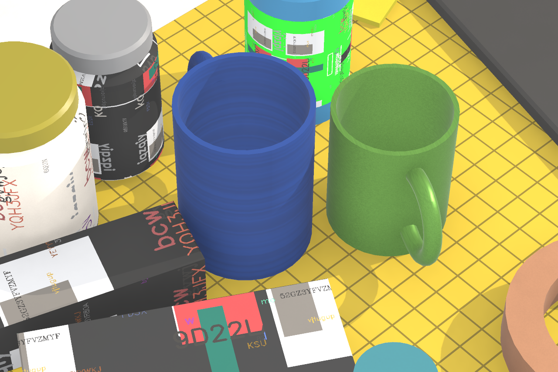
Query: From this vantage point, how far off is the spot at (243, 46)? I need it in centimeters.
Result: Relative to the camera, the spot at (243, 46) sits at a depth of 100 cm.
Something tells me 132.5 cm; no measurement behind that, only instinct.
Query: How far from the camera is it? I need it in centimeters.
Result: The spot at (243, 46) sits 100 cm from the camera.
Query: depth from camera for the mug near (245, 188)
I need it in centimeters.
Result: The z-distance from the camera to the mug near (245, 188) is 81.9 cm.
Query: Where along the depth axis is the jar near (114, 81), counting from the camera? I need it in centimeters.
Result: In camera coordinates, the jar near (114, 81) has a depth of 86.1 cm.
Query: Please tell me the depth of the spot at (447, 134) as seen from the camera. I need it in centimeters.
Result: In camera coordinates, the spot at (447, 134) has a depth of 83.6 cm.
